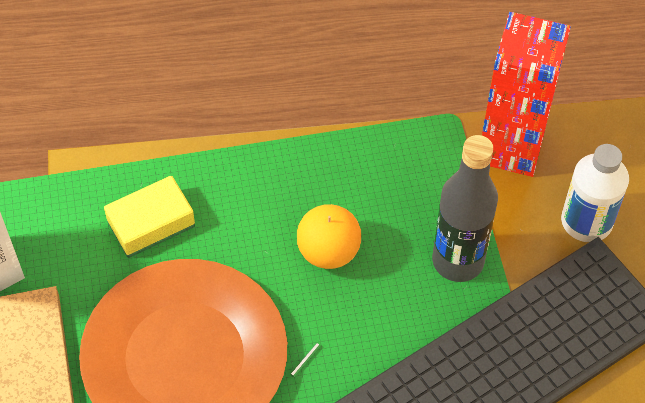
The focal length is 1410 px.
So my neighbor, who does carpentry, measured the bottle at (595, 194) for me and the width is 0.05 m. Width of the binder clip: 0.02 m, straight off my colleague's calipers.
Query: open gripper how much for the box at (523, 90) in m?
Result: 0.06 m.
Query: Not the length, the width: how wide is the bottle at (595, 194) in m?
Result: 0.05 m.
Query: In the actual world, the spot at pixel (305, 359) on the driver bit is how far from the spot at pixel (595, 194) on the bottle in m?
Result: 0.31 m.
